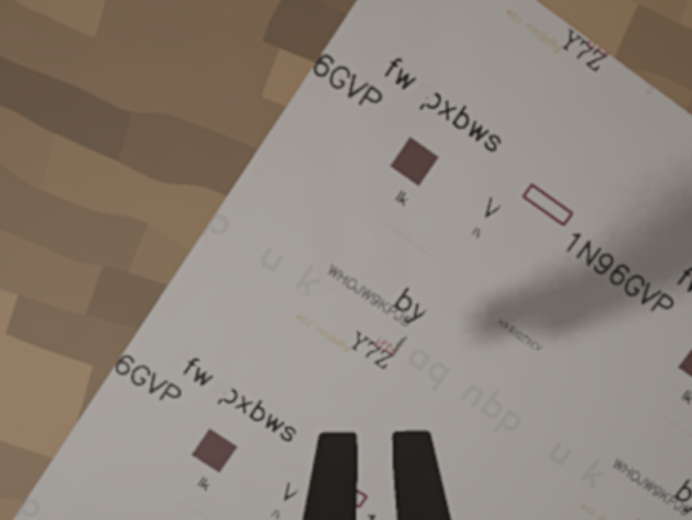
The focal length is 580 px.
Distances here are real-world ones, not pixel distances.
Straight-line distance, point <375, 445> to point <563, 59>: 15 cm.
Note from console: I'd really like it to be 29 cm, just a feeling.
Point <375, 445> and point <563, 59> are 15 cm apart.
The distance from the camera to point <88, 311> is 20.9 cm.
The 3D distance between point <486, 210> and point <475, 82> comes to 4.4 cm.
